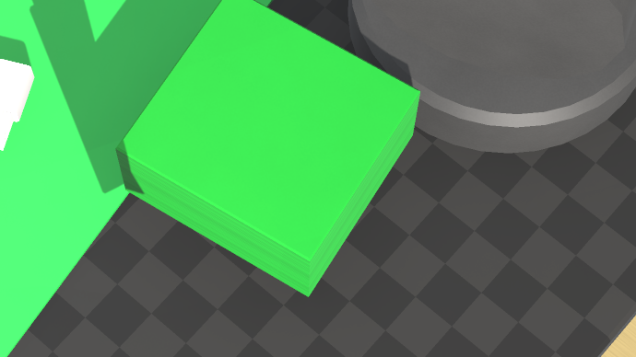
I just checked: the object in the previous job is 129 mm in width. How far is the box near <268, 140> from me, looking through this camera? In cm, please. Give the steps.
Physical span ≈ 9.7 cm
Endpoints: (166, 78), (371, 198)
Apparent span = sqrt((371 - 166)^2 + (198 - 78)^2) = 238 px
Focal length ≈ 1670 px
Distance from the camera = focal length * physical span / apparent span = 1670 * 9.7 / 238 = 68.1 cm
